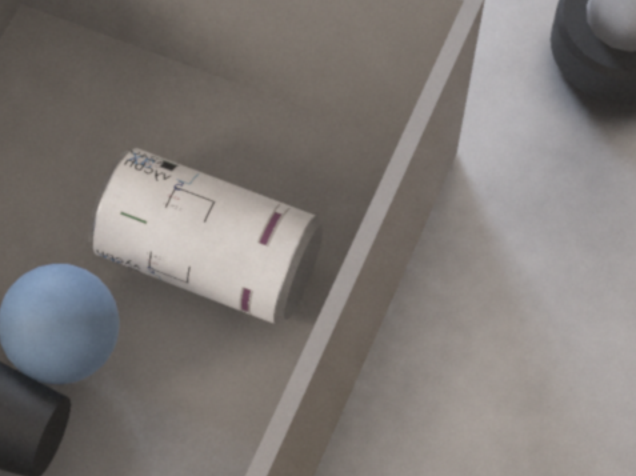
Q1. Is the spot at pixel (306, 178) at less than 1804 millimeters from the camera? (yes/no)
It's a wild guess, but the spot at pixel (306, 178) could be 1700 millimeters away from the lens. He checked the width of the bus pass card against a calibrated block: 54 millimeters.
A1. Yes.

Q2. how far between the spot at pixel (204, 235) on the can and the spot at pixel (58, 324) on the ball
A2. About 102 millimeters.

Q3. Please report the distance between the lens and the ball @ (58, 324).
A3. About 1123 millimeters.

